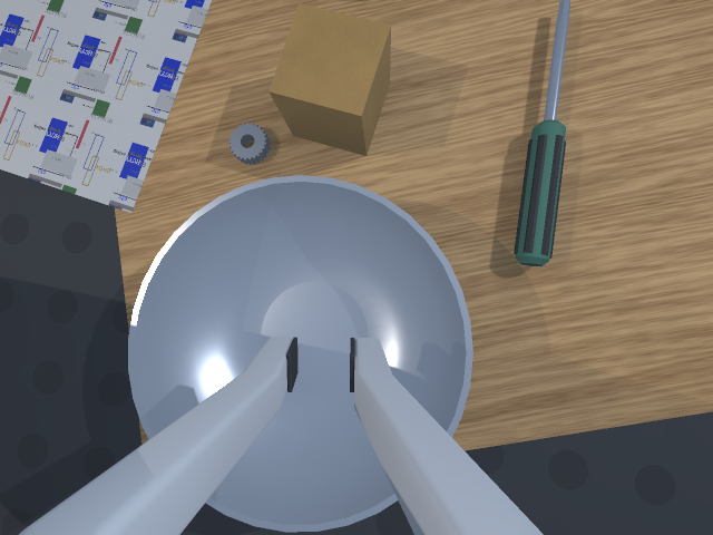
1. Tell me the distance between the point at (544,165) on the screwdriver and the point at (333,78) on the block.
~119mm
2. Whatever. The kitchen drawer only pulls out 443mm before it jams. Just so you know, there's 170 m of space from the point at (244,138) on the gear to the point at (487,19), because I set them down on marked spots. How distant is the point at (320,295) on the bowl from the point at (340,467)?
~89mm
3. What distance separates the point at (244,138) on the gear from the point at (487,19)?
I think there's been a mix-up: it looks like 166mm, not 170 m.
